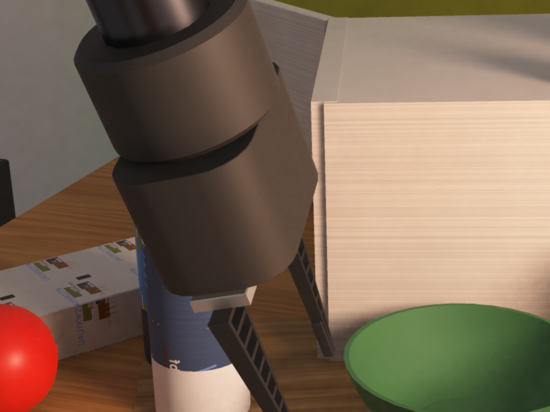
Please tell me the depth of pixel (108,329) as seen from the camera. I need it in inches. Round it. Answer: 31
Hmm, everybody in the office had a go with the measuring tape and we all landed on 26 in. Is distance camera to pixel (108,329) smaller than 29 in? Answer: yes
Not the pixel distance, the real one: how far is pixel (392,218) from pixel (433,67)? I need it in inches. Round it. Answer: 4
